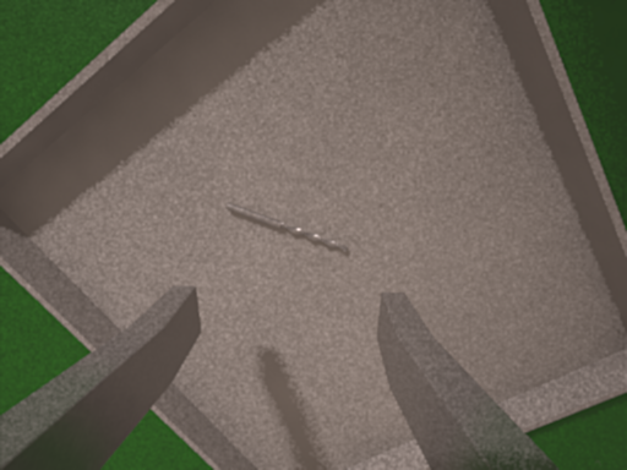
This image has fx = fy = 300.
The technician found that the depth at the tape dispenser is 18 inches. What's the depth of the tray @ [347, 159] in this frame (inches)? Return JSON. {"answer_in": 5}
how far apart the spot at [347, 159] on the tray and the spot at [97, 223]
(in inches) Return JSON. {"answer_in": 5}
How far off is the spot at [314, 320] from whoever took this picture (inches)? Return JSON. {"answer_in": 6}
